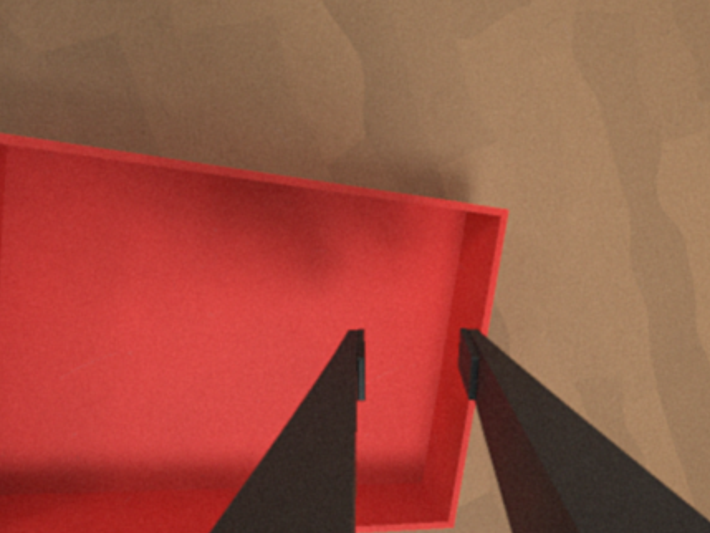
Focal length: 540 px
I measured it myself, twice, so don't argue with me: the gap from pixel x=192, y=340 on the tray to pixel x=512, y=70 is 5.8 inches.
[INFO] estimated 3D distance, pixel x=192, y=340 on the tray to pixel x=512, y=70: 5.8 inches
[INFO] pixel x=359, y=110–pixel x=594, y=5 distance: 4 inches
